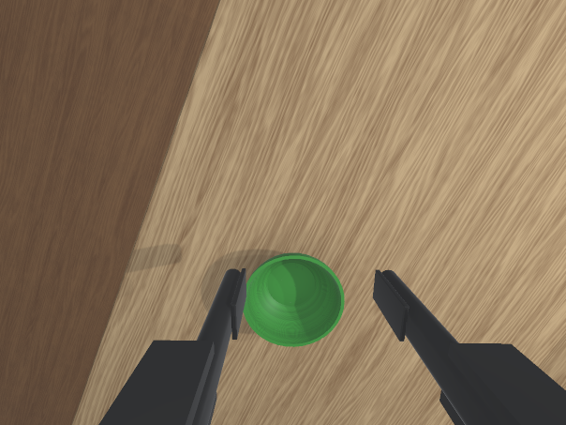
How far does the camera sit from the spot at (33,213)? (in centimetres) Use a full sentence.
The z-distance from the camera to the spot at (33,213) is 112 centimetres.

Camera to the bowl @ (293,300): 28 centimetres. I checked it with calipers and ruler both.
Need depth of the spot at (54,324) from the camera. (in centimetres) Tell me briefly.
The spot at (54,324) sits 124 centimetres from the camera.

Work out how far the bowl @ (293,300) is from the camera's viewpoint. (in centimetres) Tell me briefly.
The camera depth at the bowl @ (293,300) is 28 centimetres.

